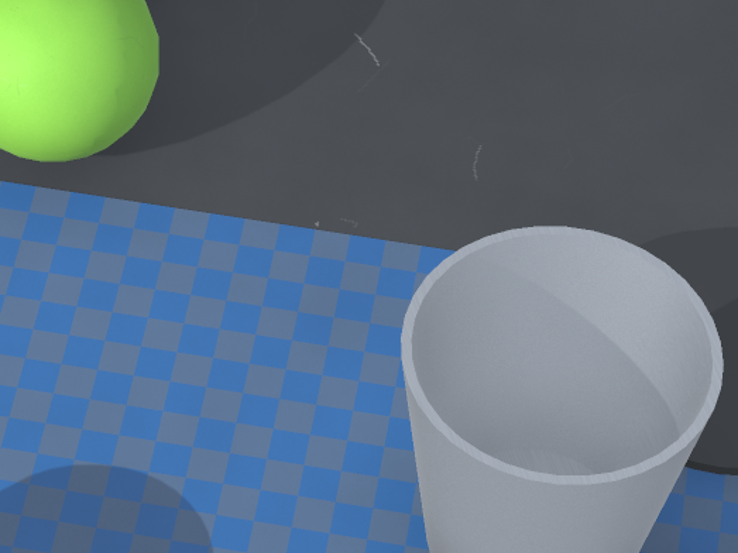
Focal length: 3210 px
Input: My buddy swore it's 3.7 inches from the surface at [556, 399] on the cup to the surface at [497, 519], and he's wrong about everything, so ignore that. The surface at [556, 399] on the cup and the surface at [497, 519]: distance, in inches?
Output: 3.2 inches.
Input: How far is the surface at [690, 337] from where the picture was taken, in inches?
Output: 36.5 inches.
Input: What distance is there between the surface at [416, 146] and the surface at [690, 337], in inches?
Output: 7 inches.
